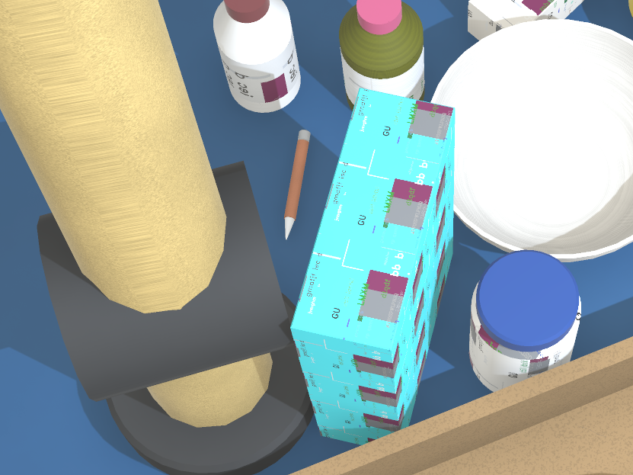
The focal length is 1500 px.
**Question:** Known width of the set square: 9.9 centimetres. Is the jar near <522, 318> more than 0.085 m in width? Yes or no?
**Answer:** No

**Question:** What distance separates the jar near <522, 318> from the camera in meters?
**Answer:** 0.933 m

